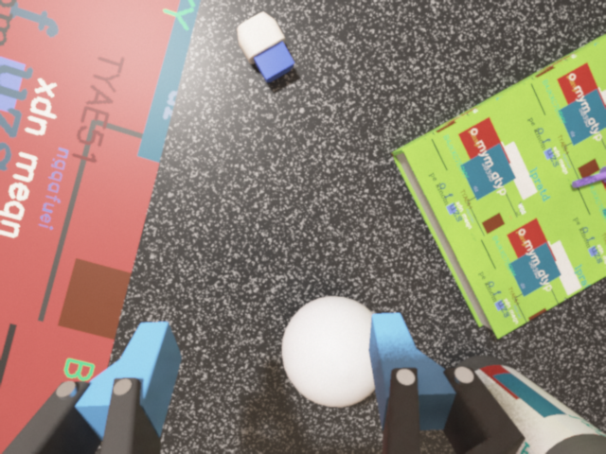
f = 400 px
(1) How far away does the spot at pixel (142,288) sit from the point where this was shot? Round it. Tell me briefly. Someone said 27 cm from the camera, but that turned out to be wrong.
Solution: Its depth is about 23 cm.
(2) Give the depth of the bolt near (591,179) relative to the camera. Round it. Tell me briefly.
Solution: Roughly 22 cm from the viewpoint.
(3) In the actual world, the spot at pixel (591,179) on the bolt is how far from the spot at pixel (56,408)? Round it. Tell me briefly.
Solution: They're about 26 cm apart.
